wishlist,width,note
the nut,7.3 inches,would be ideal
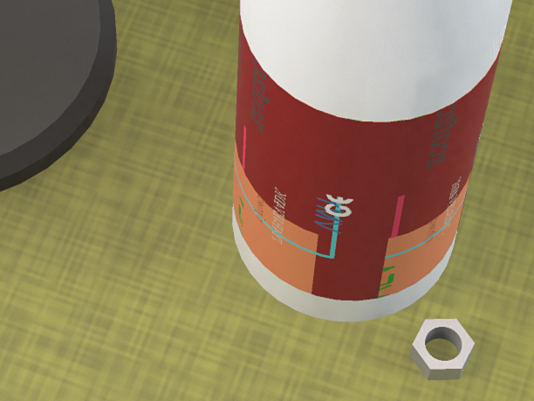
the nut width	0.6 inches.
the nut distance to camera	23.8 inches.
